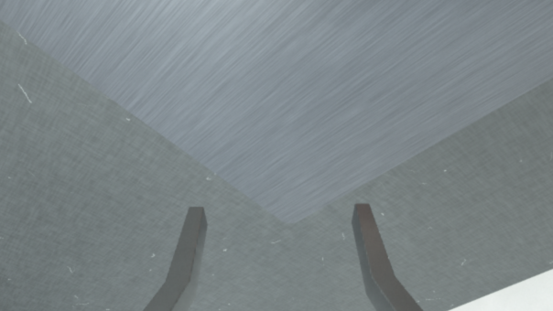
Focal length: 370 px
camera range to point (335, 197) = 296 millimetres.
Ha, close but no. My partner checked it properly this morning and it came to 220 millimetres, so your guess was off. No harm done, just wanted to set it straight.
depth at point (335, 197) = 220 millimetres.
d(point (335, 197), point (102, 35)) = 147 millimetres.
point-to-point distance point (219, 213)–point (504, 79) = 171 millimetres.
